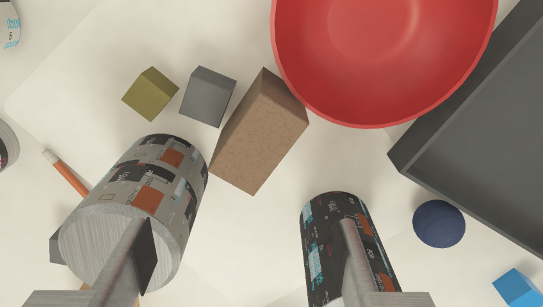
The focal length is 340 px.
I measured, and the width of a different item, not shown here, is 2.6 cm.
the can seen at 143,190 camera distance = 20.9 cm.
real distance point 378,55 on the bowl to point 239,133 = 12.5 cm.
